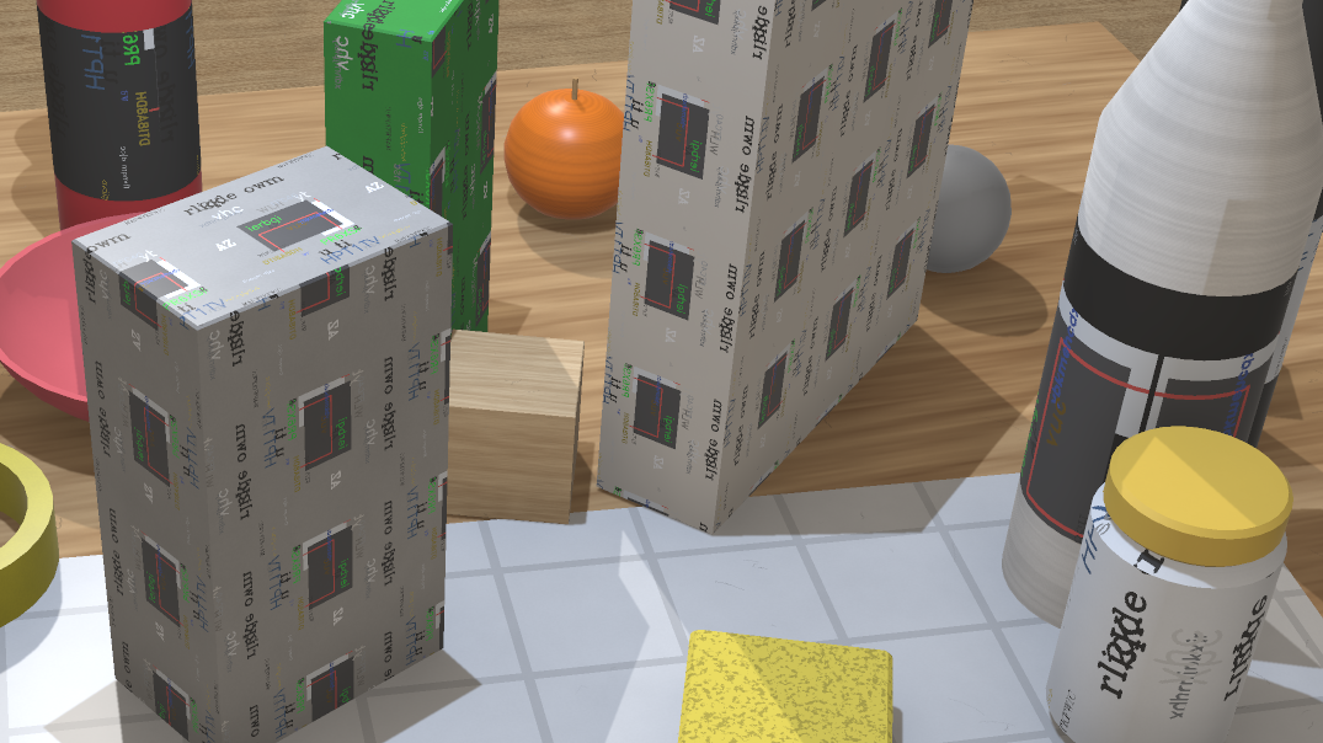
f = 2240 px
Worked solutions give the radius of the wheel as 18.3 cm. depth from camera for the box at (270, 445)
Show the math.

Real span ≈ 11.0 cm
Opposite edges: (95, 477), (447, 442)
Apparent span = √((447 − 95)² + (477 − 442)²) = 354 px
Depth = focal length × real span / apparent span = 2240 × 11.0 / 354 = 69.6 cm
